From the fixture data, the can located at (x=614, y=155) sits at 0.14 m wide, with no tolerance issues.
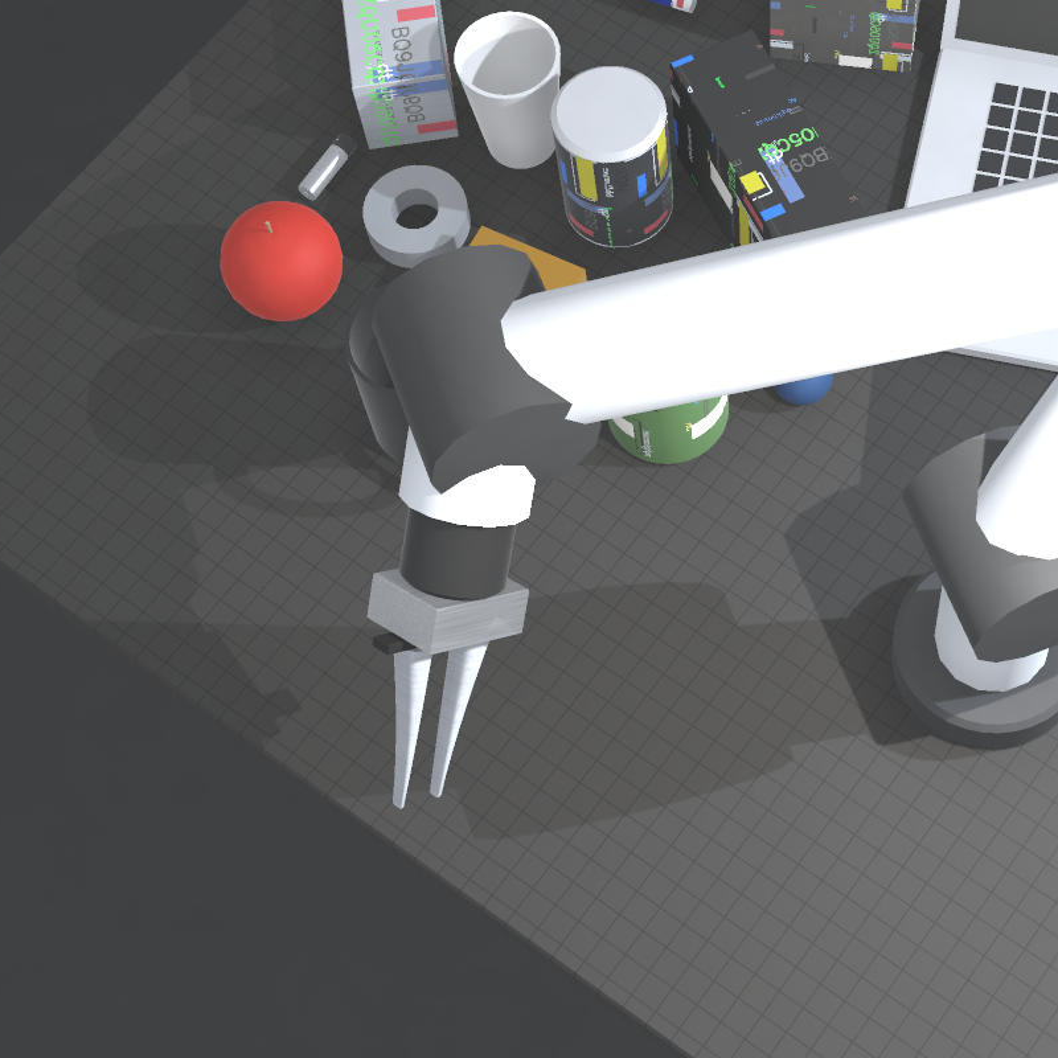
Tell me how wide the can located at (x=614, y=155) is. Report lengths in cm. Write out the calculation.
Physical span ≈ 14.0 cm (from the question)
No estimate is needed, so the answer is 14.0 cm.
